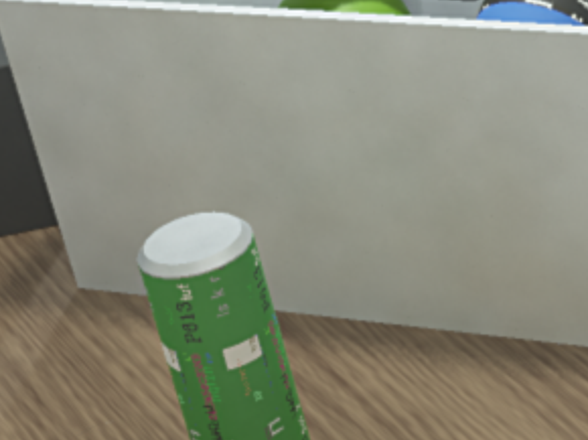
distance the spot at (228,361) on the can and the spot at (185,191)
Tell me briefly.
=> About 0.2 meters.
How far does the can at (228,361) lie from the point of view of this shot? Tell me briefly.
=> About 1.6 meters from the camera.
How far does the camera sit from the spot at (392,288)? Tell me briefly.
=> Looks like 1.8 meters.
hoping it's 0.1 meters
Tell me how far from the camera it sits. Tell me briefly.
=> About 1.8 meters from the camera.
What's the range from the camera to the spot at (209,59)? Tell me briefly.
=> Maybe 1.7 meters.
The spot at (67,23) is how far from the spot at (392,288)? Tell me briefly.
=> Around 0.2 meters, point to point.
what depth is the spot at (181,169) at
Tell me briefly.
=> 1.8 meters from the camera.
